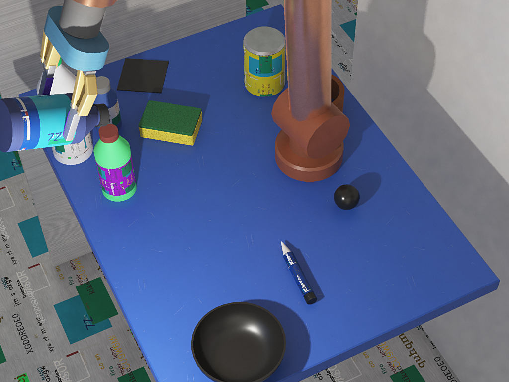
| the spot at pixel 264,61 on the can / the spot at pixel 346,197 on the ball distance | 0.3 meters |
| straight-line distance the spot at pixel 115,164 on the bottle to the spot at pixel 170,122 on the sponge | 0.18 meters |
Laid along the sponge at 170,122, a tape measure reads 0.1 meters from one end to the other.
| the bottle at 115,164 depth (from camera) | 1.51 meters |
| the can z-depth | 1.65 meters |
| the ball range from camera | 1.53 meters |
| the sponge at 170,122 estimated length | 0.1 meters |
